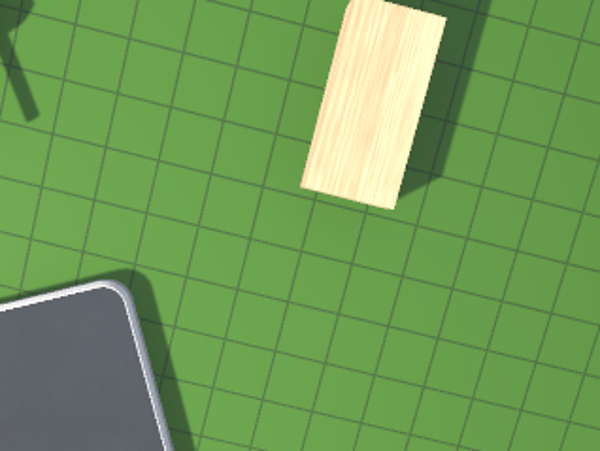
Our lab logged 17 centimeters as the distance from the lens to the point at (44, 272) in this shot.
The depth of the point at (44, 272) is 17 centimeters.
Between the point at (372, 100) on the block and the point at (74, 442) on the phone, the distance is 11.8 centimeters.
